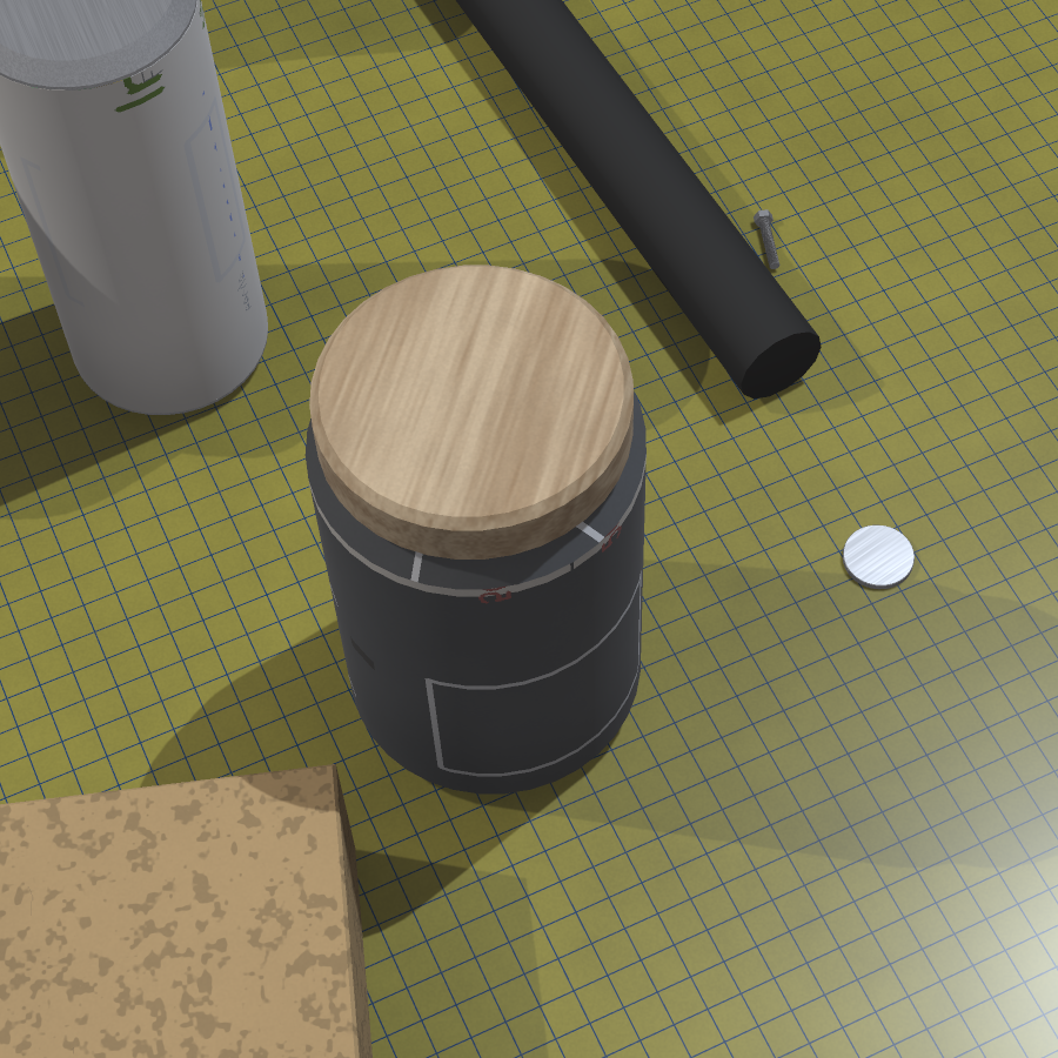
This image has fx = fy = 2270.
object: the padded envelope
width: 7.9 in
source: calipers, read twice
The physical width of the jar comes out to 2.7 in.
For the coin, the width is 0.7 in.
